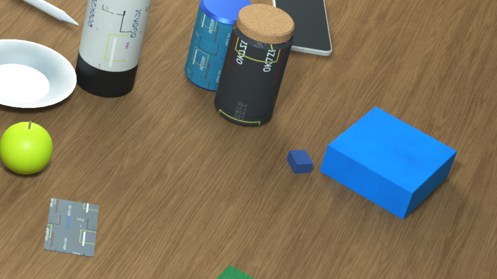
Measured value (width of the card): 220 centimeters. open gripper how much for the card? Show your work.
220 centimeters can't be right, so I'll go by the picture.
Distance ≈ 153.7 cm
Endpoints: (47, 223), (96, 231)
Apparent span = √((96 - 47)² + (231 - 223)²) = 50 px
Focal length ≈ 1410 px
Physical span = distance · apparent span / focal length = 153.7 · 50 / 1410 = 5.5 cm
